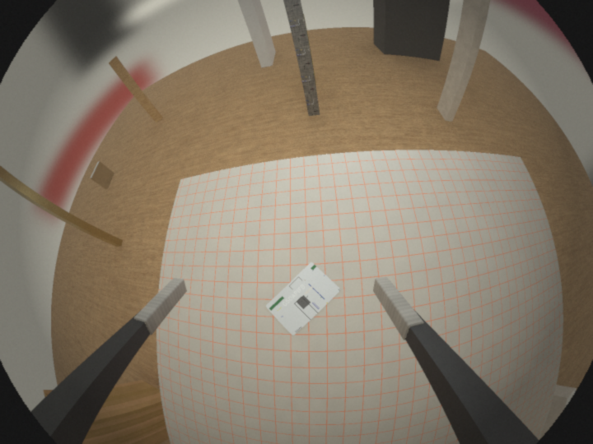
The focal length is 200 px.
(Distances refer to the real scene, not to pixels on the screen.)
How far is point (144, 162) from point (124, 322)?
Taking depth into account, point (144, 162) and point (124, 322) are 66in apart.
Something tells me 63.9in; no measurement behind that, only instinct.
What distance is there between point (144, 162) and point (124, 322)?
The vector from point (144, 162) to point (124, 322) has a length of 66in.
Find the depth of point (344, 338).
The distance between the lens and point (344, 338) is 8.6in.
